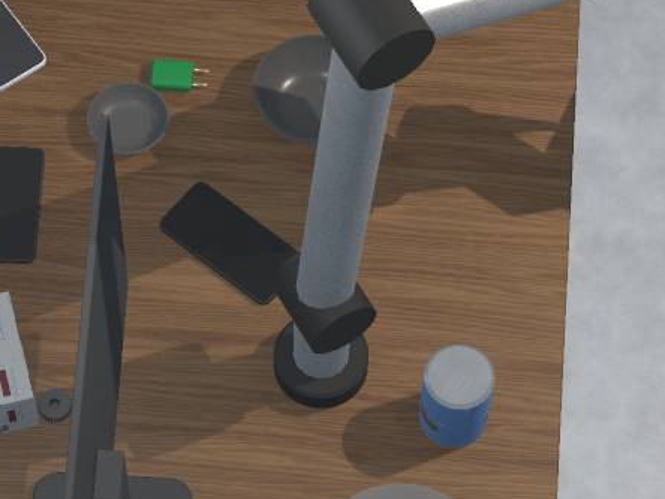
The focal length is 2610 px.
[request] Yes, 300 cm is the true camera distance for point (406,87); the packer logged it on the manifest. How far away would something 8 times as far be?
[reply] 2400 cm
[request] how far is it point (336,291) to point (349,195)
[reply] 19 cm
